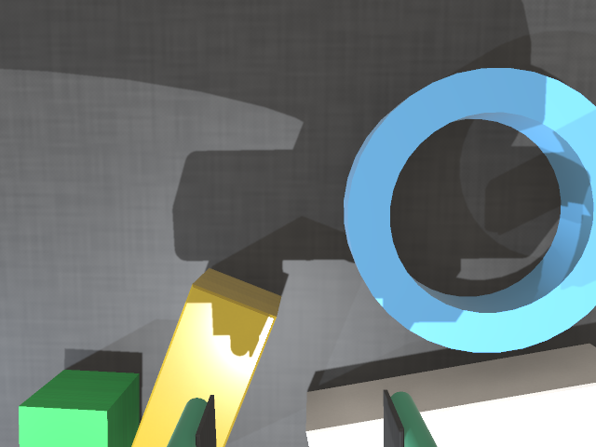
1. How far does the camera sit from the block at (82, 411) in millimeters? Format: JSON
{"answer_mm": 185}
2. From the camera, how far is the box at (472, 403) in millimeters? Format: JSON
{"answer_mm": 181}
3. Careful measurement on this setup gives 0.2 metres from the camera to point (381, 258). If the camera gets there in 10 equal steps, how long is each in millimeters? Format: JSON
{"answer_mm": 20}
